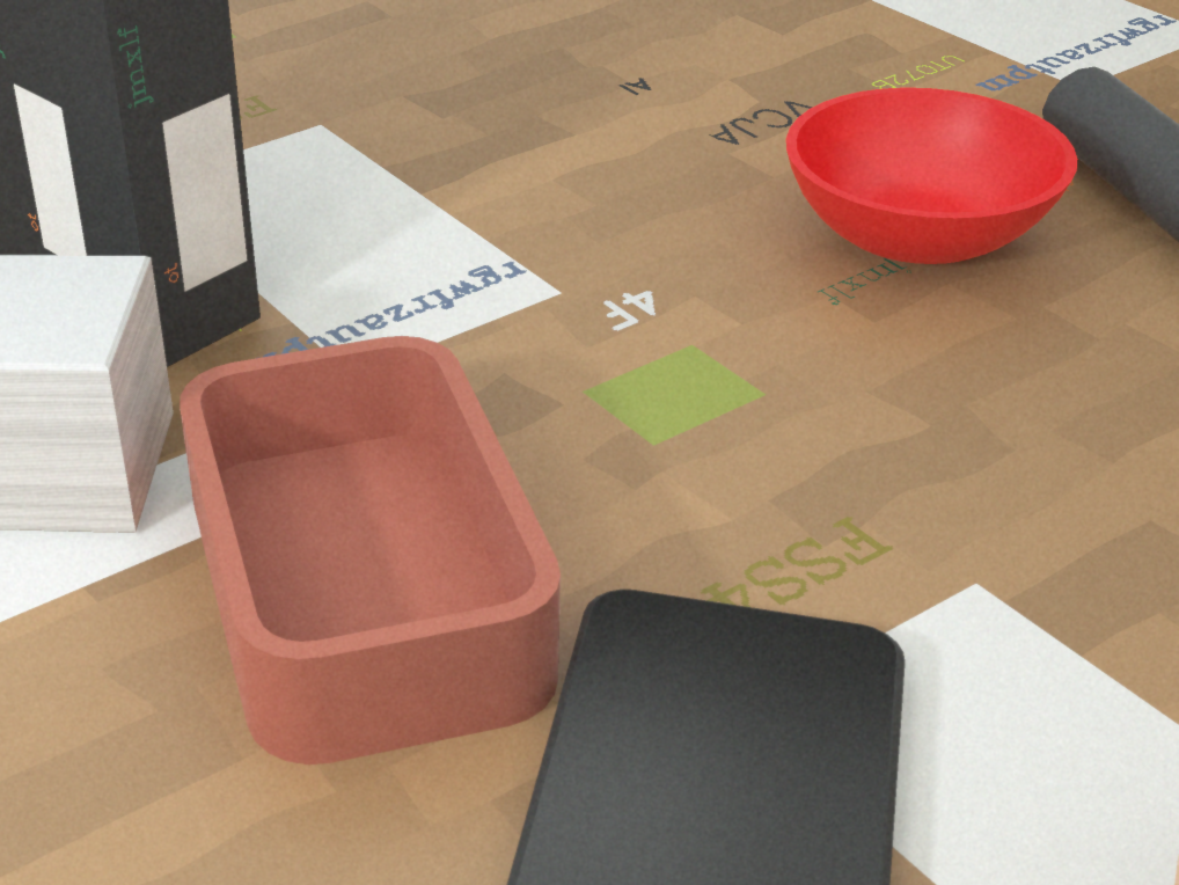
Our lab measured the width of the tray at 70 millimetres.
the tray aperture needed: 70 millimetres
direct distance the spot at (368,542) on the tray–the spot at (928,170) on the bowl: 235 millimetres
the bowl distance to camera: 530 millimetres
